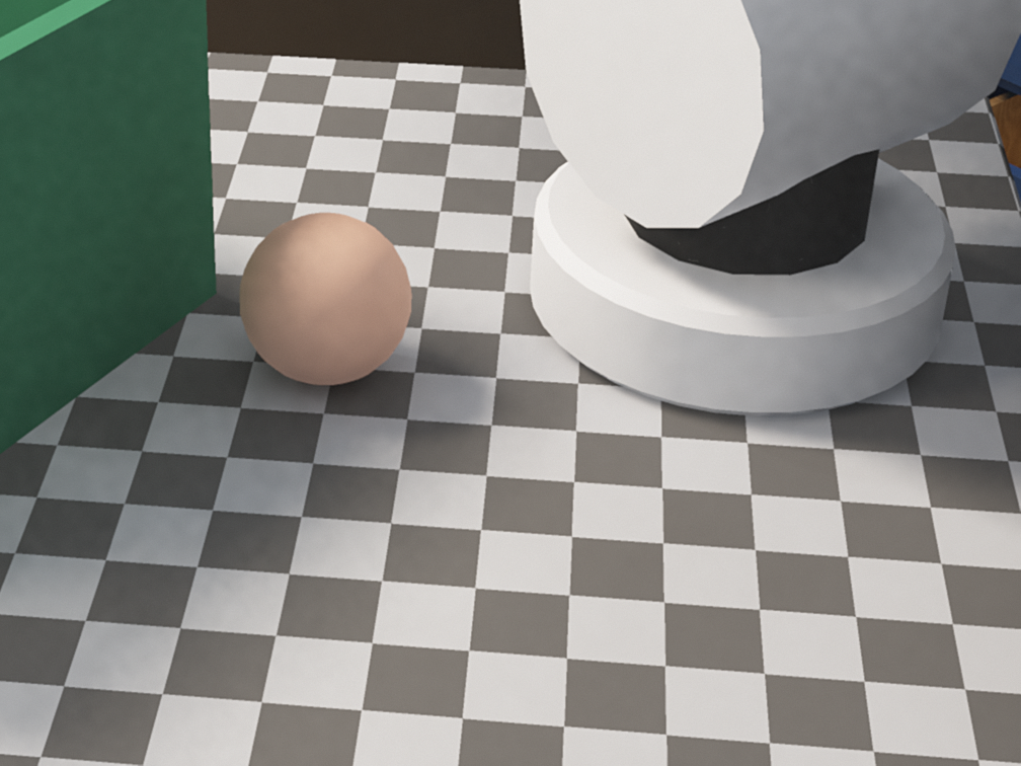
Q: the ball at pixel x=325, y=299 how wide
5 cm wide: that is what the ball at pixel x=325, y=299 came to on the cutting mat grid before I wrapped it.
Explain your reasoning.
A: True span = 5.0 cm (given)
So the width is 5.0 cm.
